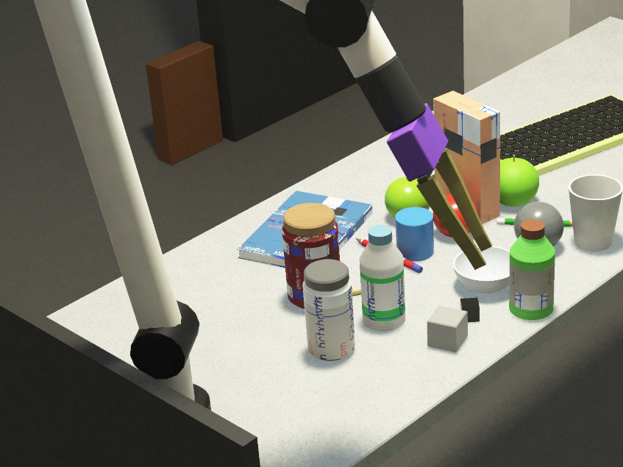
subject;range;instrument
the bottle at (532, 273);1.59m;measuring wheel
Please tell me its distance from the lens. The bottle at (532, 273) sits 1.59m from the camera.
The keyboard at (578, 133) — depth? Relative to the camera, the keyboard at (578, 133) sits at a depth of 1.98m.
